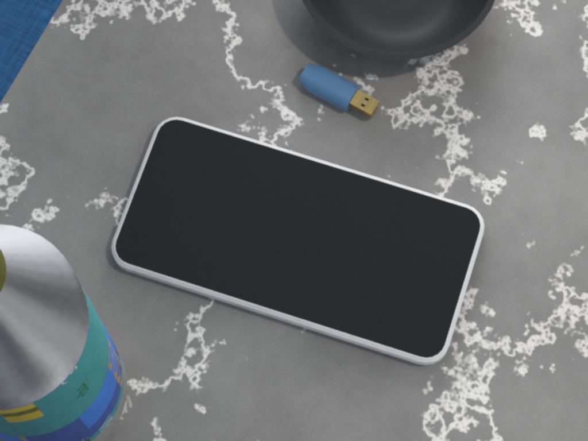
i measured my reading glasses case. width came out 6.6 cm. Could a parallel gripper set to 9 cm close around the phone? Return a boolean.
True
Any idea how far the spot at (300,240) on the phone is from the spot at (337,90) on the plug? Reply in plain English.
~7.5 cm
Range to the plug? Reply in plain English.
Looks like 69.2 cm.
